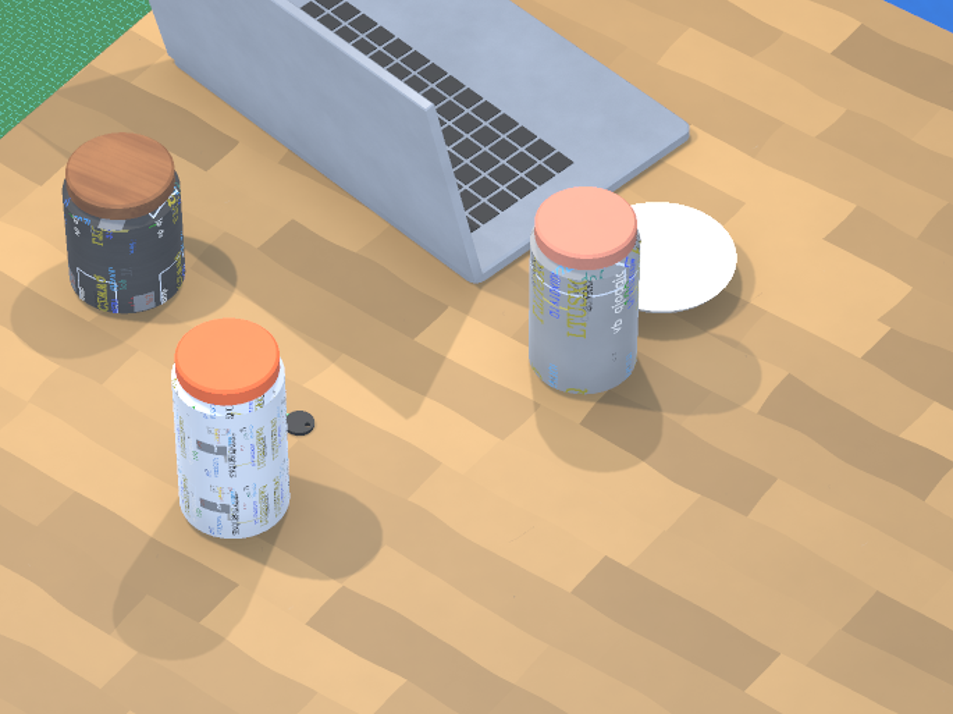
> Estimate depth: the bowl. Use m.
3.32
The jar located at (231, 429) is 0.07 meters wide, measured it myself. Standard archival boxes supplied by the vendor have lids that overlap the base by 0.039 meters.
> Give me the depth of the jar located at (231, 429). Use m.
2.89
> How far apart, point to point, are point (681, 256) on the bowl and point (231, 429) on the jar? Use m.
0.4
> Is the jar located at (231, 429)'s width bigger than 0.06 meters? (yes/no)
yes
